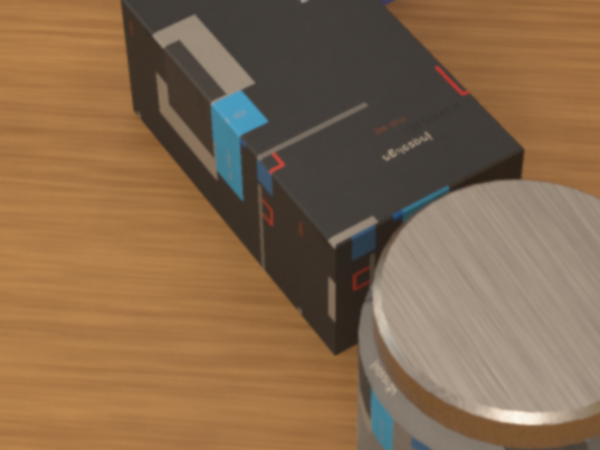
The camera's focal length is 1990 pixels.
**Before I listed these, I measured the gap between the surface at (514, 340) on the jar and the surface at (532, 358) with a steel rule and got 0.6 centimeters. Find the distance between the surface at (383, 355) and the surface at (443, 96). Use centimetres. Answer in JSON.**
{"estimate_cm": 13}

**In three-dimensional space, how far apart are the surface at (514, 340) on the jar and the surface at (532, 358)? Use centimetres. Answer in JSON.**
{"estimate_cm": 0.6}

